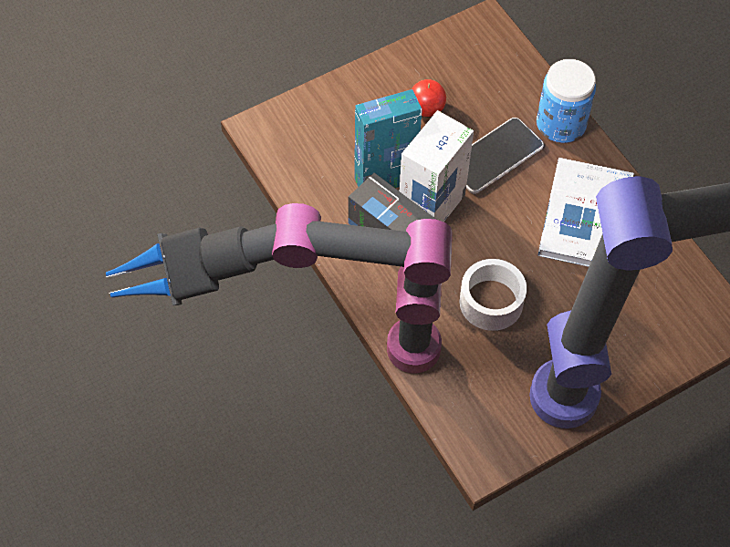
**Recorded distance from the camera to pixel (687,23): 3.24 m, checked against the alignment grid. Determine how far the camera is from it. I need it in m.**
3.24 m

